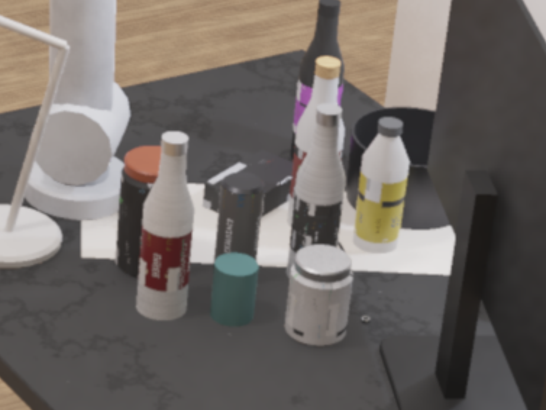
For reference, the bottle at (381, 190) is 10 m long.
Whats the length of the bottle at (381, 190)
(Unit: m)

About 0.18 m, going by the photo. Is 10 m a typo?

